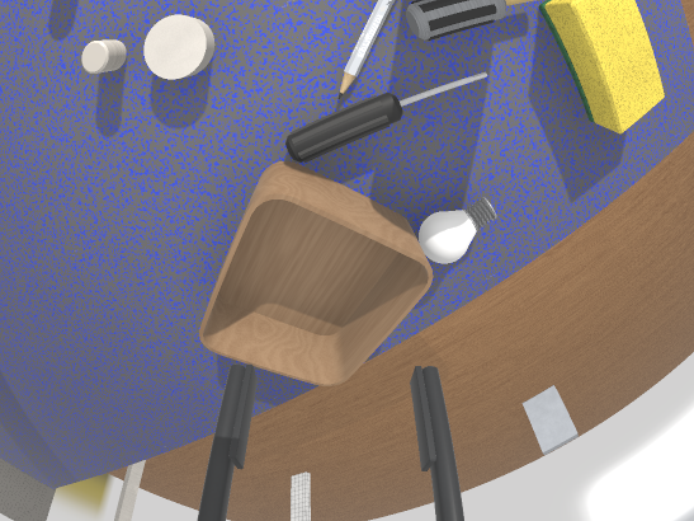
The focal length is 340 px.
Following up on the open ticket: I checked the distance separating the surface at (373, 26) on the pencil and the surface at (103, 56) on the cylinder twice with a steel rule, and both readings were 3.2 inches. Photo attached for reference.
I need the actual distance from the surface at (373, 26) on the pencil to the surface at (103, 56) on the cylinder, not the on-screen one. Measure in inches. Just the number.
3.2
